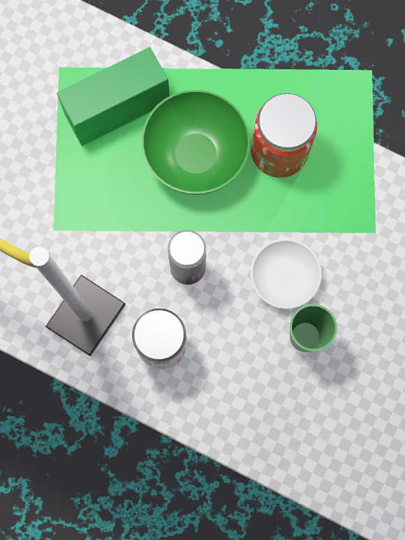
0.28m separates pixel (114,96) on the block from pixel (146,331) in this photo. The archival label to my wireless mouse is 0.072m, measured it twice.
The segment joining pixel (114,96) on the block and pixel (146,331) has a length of 0.28m.
